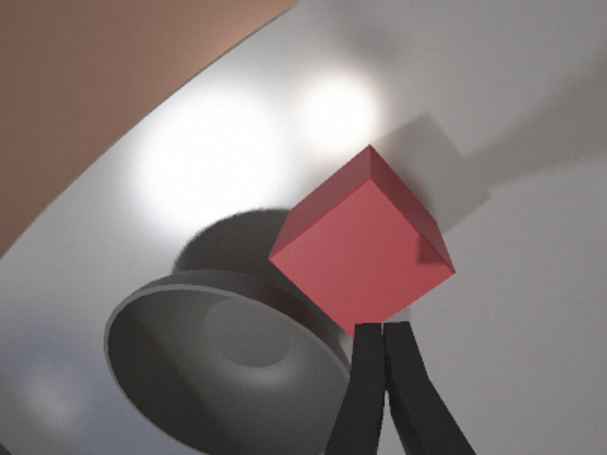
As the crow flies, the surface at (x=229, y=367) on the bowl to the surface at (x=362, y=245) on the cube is 16.8 cm.
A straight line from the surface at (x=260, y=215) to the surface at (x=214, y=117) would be 6 cm long.
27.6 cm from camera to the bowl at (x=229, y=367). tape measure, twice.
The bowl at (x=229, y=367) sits 27.6 cm from the camera.
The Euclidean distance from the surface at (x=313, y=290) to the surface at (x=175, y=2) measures 86.6 cm.
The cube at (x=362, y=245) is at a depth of 16.2 cm.
